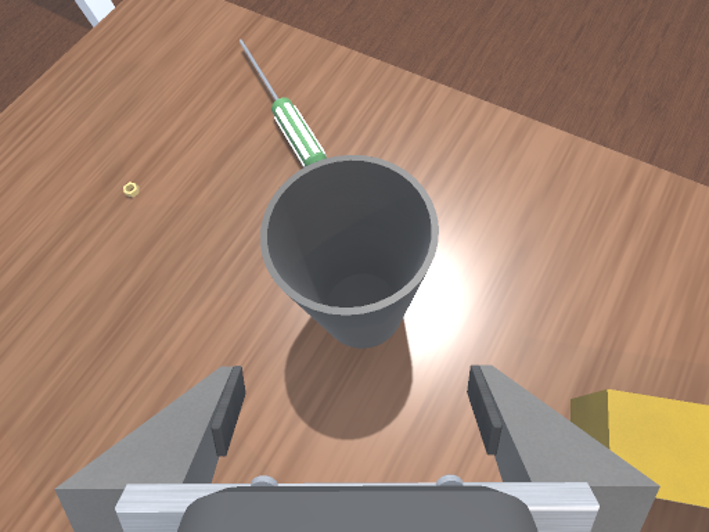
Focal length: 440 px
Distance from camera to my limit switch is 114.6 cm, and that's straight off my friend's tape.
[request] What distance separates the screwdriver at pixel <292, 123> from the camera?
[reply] about 33 cm
